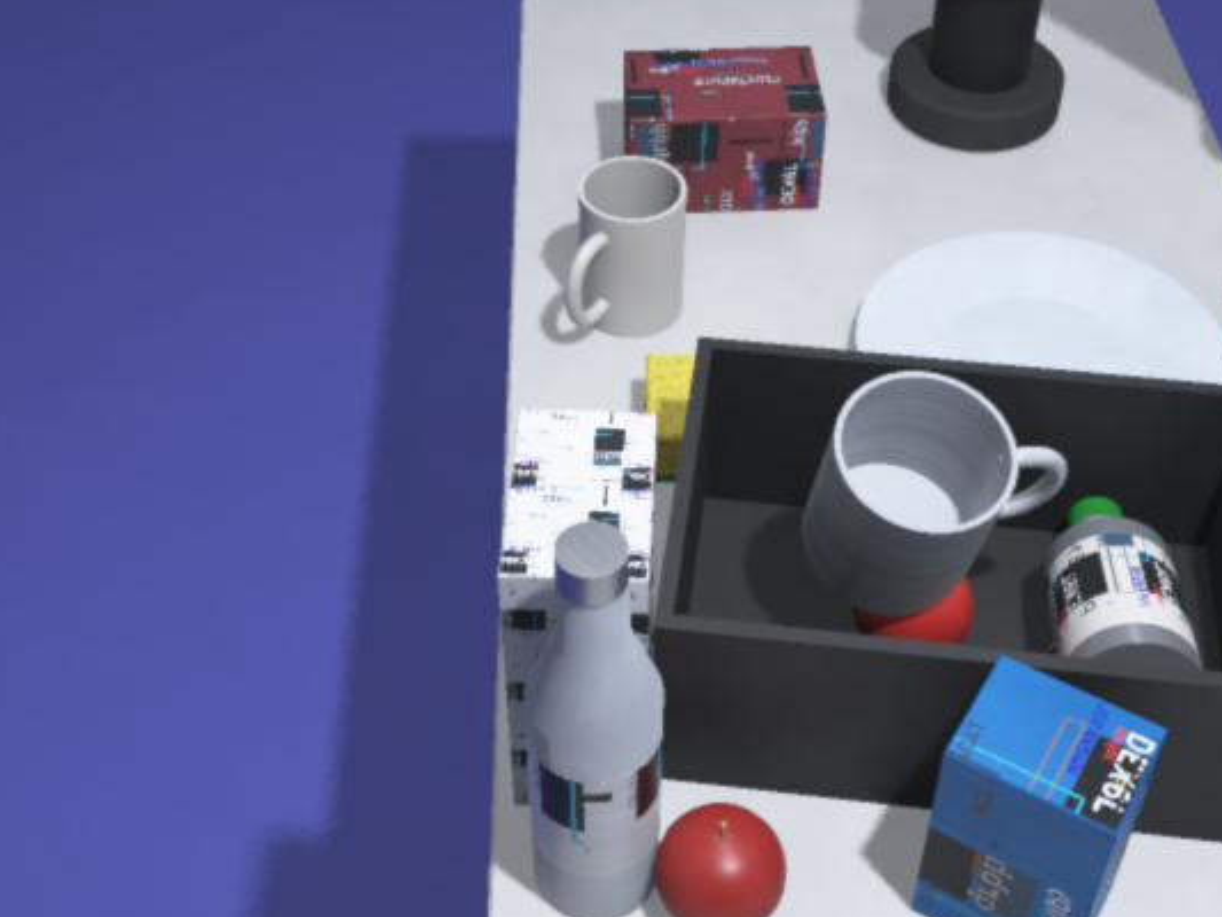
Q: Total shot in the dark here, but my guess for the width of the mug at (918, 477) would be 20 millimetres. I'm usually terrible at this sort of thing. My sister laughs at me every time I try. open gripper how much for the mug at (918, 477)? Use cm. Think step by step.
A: Depth ≈ 88.0 cm
Endpoints: (821, 577), (991, 407)
Size in the image = √((991 − 821)² + (577 − 407)²) = 240 px
Focal length ≈ 1790 px
Actual size = depth × size in the image ÷ focal length = 88.0 × 240 ÷ 1790 = 11.8 cm
